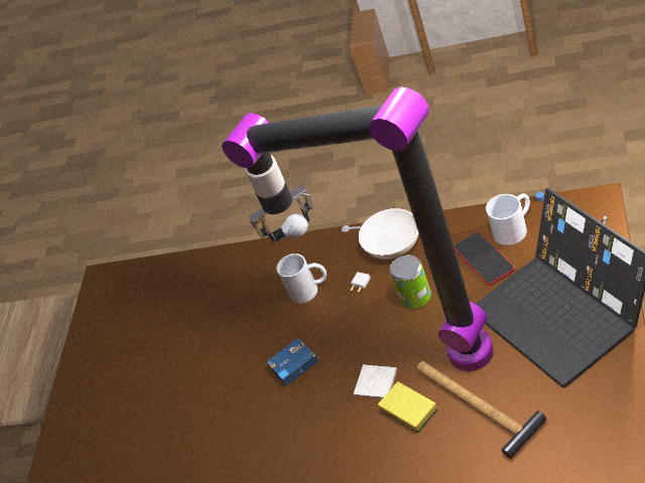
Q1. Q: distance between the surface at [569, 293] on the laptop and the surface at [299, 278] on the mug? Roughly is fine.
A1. 0.6 metres

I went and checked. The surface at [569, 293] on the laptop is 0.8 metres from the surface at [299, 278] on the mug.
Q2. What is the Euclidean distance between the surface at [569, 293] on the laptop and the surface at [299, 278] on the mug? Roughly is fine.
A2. 0.8 metres

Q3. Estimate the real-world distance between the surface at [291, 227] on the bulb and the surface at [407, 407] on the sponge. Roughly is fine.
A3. 0.6 metres

